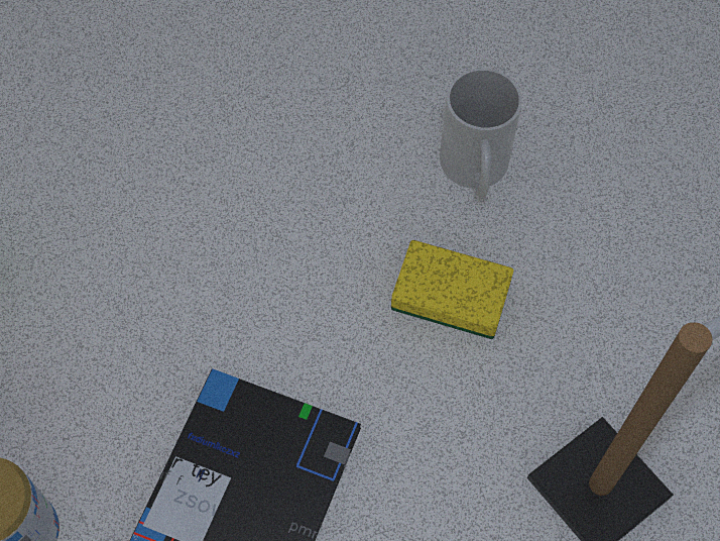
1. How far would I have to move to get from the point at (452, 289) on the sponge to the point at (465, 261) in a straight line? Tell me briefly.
Estimated: 1.3 inches.
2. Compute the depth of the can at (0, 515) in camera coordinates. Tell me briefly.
37.2 inches from the camera.
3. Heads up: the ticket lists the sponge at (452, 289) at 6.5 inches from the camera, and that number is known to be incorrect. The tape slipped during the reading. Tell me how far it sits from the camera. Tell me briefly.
Roughly 44.4 inches from the viewpoint.
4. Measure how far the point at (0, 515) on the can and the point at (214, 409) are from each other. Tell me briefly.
About 8.8 inches, straight-line.
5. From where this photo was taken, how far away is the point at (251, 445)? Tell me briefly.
Somewhere near 42.3 inches.
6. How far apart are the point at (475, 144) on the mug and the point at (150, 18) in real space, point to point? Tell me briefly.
Looks like 16.5 inches.
